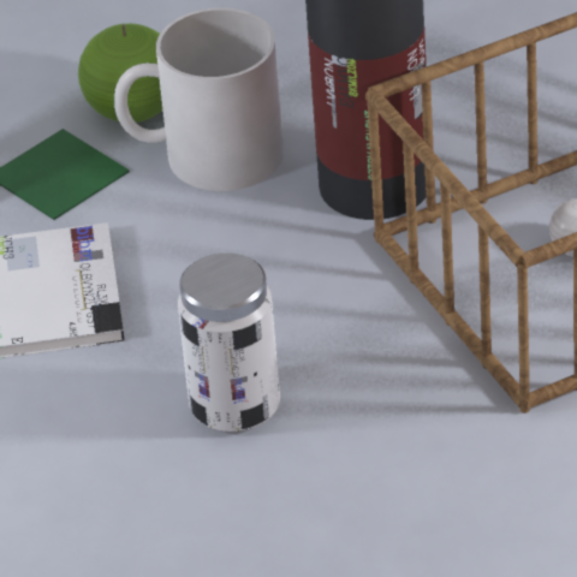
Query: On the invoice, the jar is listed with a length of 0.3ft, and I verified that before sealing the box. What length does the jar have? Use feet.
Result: The span of the jar along its longest direction is 0.3ft.
